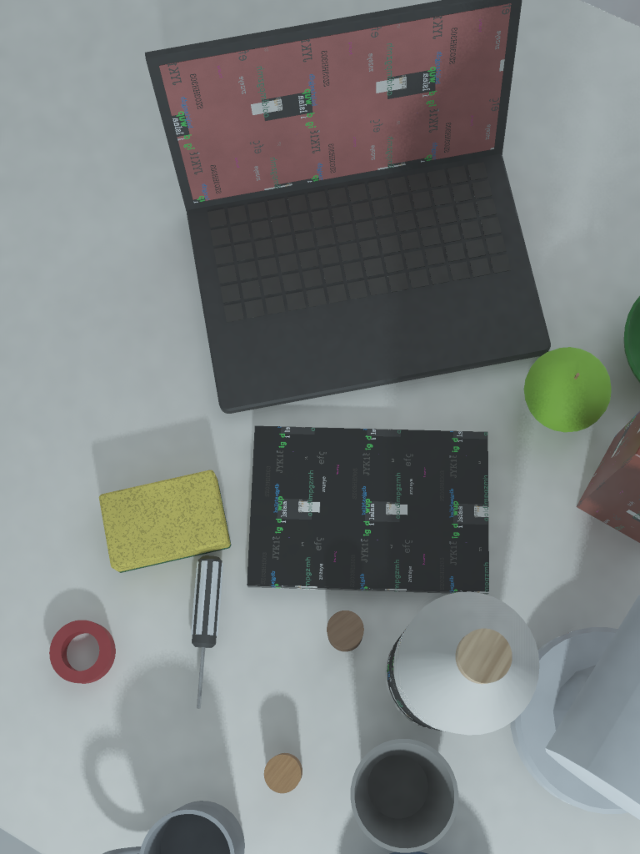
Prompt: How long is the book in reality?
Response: 20.3 centimetres or so.

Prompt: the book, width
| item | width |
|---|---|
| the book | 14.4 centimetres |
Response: 14.4 centimetres

